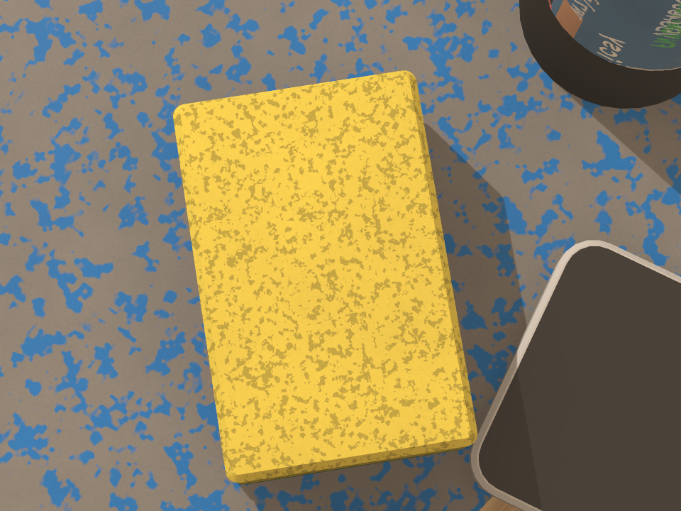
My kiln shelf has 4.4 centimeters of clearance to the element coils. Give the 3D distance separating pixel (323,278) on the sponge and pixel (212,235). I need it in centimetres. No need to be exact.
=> 3 centimeters.
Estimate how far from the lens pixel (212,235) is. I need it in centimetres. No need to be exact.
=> 41 centimeters.
